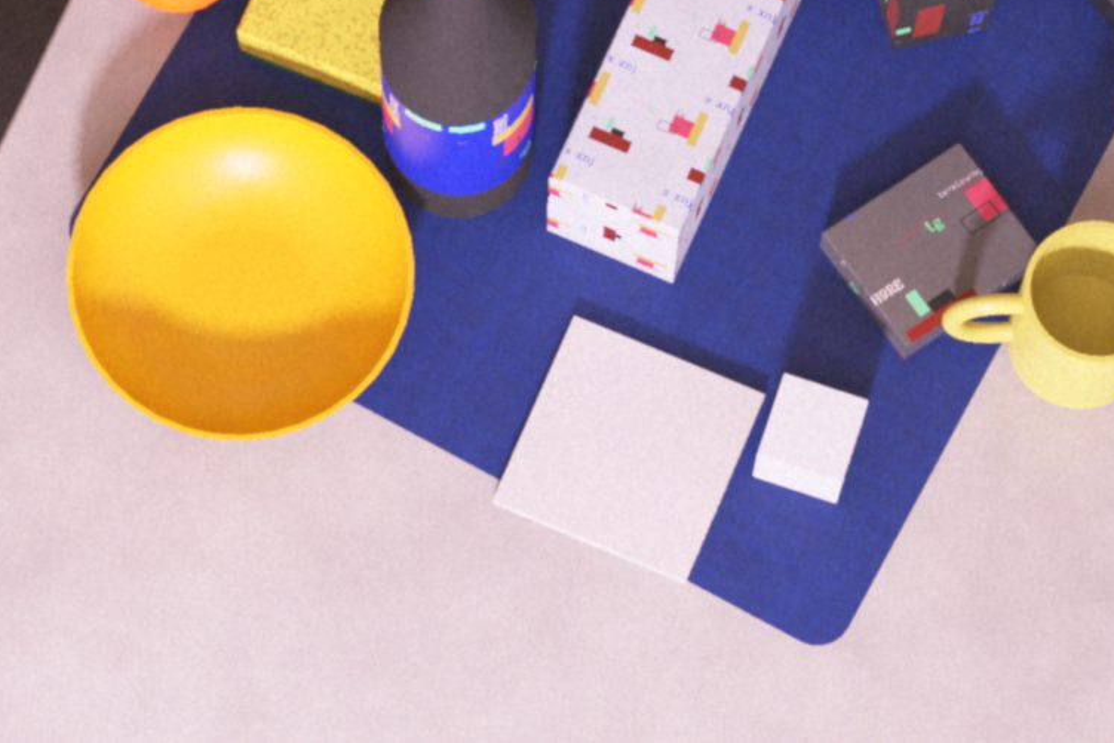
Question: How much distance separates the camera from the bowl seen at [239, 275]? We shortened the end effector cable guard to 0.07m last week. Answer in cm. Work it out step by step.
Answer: True span ~ 17.3 cm
Edges: (67, 274), (413, 274)
Span in the image = 413 - 67 = 346 px
Focal length ~ 5120 px
Depth = focal length * true span / span in the image = 5120 * 17.3 / 346 = 256.0 cm
